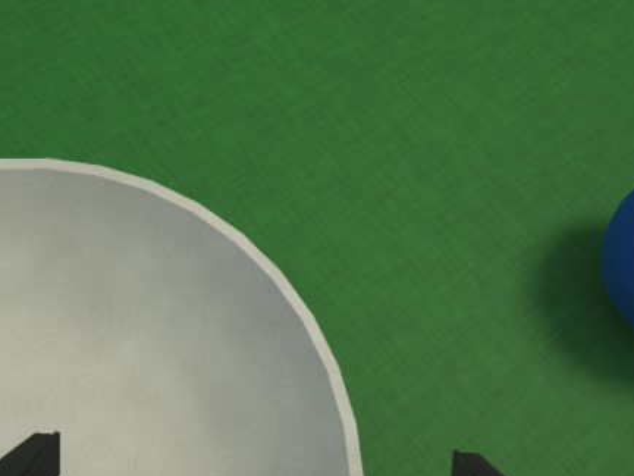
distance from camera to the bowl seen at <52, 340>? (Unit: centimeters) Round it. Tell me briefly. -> The bowl seen at <52, 340> sits 20 cm from the camera.
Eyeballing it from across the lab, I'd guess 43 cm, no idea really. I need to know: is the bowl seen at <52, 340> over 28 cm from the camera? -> No.
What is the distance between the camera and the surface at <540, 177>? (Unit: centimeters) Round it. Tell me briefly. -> The range from the camera to the surface at <540, 177> is 26 cm.
